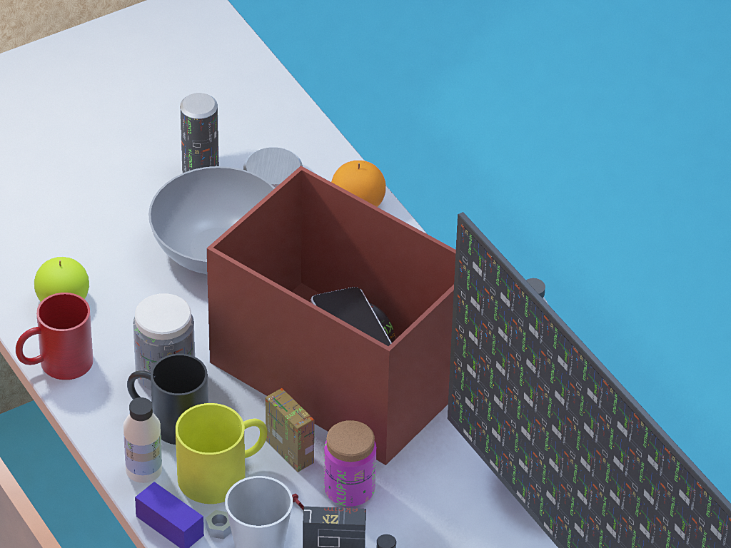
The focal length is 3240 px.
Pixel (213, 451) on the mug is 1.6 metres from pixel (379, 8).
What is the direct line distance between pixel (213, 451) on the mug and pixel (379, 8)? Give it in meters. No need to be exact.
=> I get 1.6 metres.
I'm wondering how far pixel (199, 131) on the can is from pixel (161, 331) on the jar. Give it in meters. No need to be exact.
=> Straight line: 0.3 metres.
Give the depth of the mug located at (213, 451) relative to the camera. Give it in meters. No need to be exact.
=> The camera is 3.5 metres from the mug located at (213, 451).
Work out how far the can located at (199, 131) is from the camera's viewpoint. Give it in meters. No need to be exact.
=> 3.7 metres.
